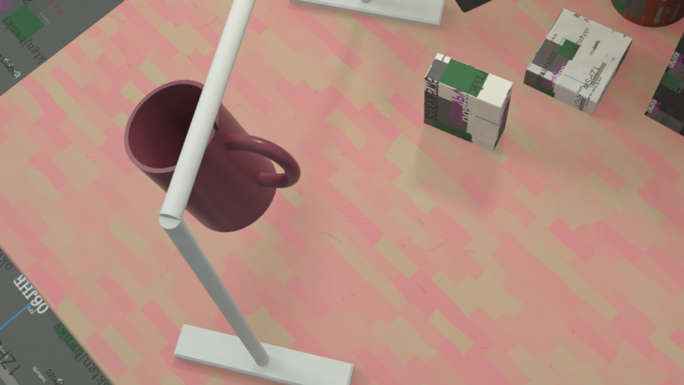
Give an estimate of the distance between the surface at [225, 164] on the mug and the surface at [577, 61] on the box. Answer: 45.7 cm
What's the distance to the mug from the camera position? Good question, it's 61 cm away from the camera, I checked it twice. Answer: 61 cm
